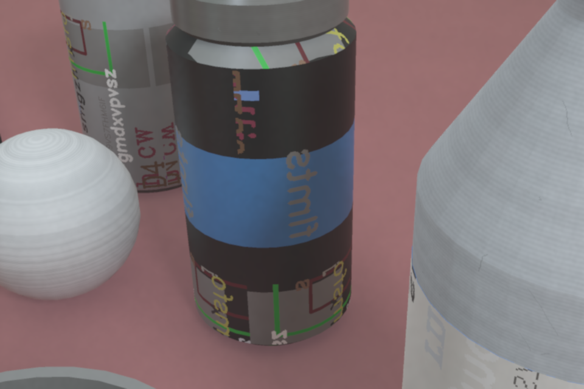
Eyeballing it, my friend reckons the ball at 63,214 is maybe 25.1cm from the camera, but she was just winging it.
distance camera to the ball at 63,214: 28.2cm
